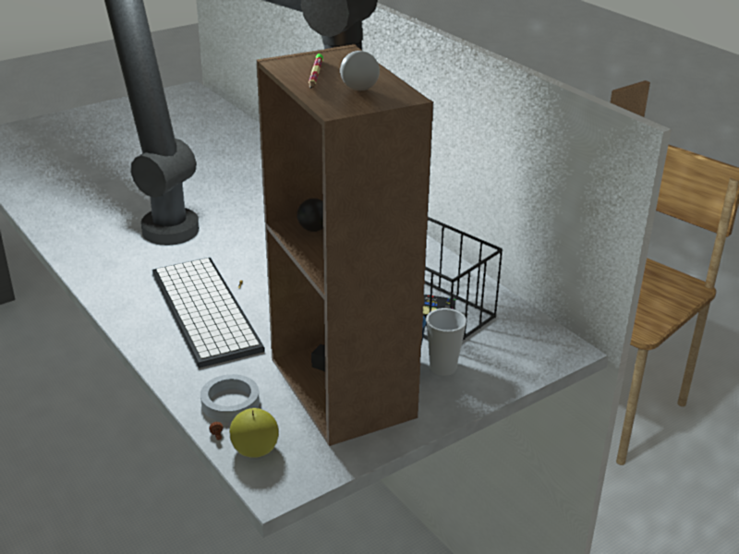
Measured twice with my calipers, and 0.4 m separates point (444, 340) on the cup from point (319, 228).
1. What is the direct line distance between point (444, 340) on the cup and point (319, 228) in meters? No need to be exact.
0.4
